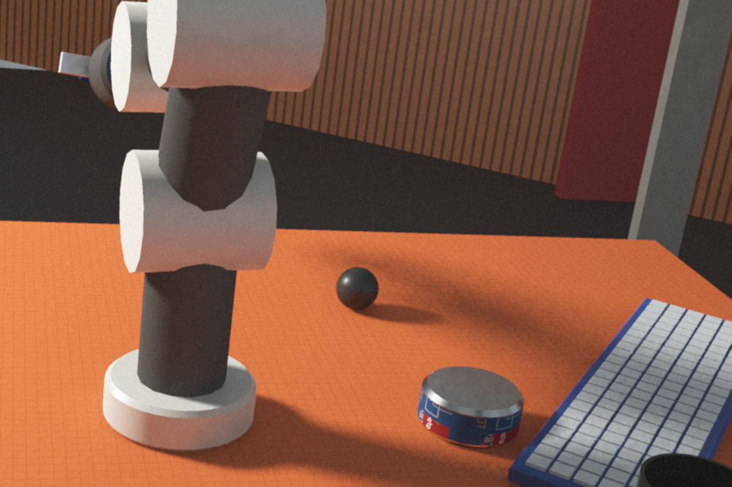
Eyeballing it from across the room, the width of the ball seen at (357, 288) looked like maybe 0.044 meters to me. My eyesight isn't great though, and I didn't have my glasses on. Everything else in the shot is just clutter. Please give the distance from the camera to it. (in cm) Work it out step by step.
Real span ≈ 4.2 cm
Edge pixels: (335, 288), (378, 288)
Apparent span = 378 - 335 = 43 px
Focal length ≈ 1220 px
Depth = focal length * real span / apparent span = 1220 * 4.2 / 43 = 119.2 cm
